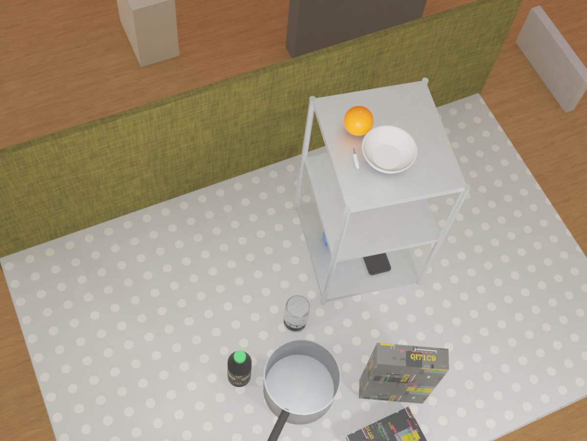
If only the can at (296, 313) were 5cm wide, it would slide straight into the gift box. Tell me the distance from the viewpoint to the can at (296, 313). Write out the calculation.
Actual span ~ 6.3 cm
Edge pixels: (284, 311), (307, 316)
Span in pixels = sqrt((307 - 284)**2 + (316 - 311)**2) = 24 px
Focal length ~ 820 px
Depth = focal length * actual span / span in pixels = 820 * 6.3 / 24 = 215.2 cm
